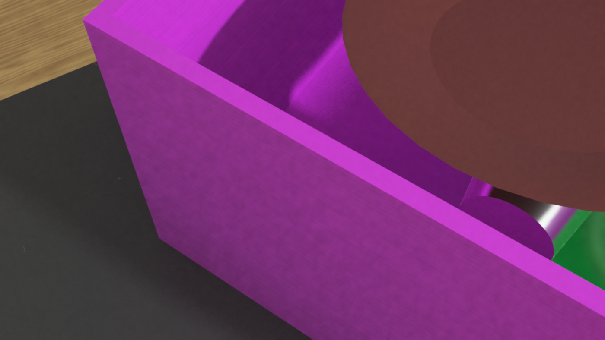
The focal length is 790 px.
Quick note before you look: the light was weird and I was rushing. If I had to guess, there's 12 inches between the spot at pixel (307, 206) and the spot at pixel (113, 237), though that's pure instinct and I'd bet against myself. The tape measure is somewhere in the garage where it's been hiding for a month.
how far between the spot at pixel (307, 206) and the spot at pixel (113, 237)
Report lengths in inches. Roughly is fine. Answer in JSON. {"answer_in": 9}
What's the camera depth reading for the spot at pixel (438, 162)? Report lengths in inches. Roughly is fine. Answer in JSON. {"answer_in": 23}
